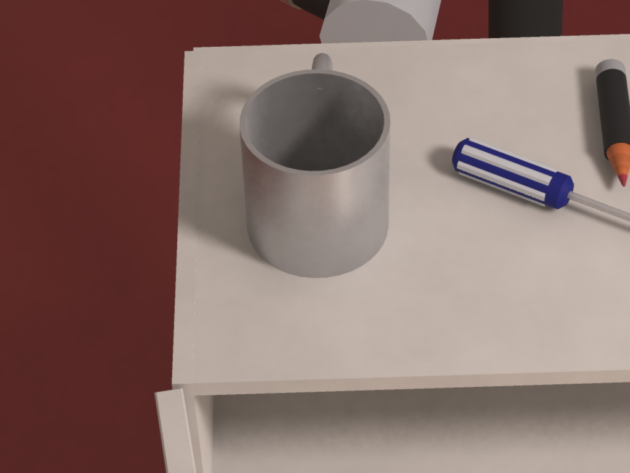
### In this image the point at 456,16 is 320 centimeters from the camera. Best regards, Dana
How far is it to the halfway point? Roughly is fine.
160 centimeters.

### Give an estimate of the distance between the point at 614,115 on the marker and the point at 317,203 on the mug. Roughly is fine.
19 centimeters.

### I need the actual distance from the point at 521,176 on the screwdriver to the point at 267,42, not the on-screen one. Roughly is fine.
227 centimeters.

